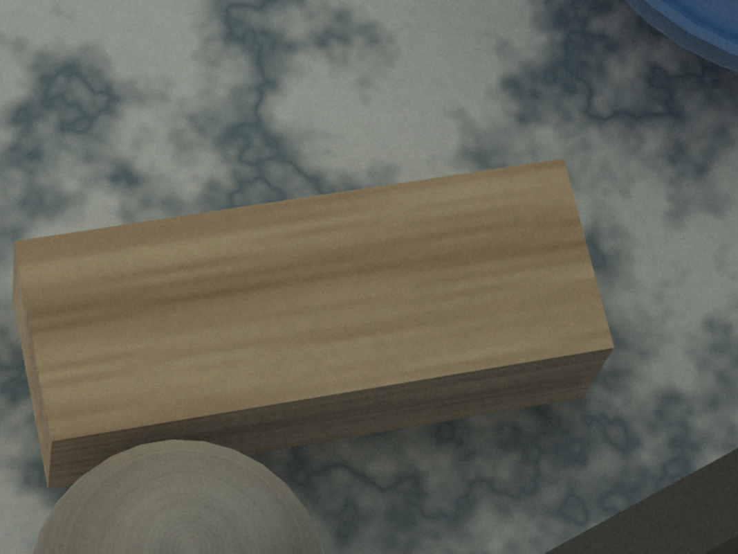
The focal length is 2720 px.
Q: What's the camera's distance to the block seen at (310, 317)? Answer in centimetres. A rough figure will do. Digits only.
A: 63
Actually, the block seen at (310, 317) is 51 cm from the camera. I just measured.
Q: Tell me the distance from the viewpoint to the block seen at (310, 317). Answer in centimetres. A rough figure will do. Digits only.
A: 51
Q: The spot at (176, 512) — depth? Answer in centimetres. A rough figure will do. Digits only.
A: 47
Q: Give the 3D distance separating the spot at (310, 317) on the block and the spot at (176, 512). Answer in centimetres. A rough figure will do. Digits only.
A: 6
